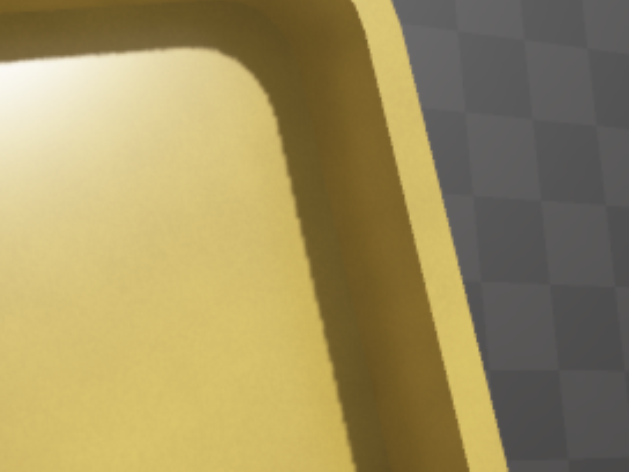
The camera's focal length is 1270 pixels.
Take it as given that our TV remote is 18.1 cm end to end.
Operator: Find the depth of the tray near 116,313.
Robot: 20.2 cm
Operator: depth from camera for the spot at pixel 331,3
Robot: 21.6 cm
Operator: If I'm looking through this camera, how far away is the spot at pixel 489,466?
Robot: 20.9 cm
